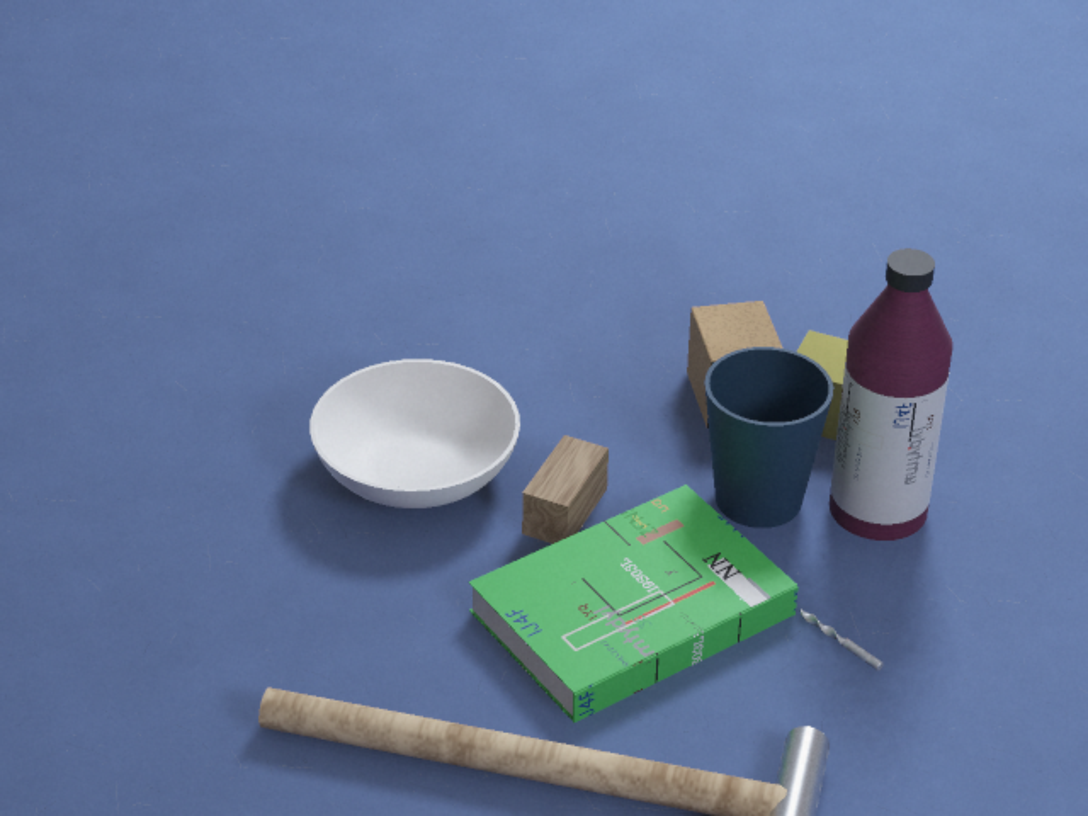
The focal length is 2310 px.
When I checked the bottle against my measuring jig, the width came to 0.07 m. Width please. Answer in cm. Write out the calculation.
Physical span ≈ 7.0 cm (given)
Answer: 7.0 cm
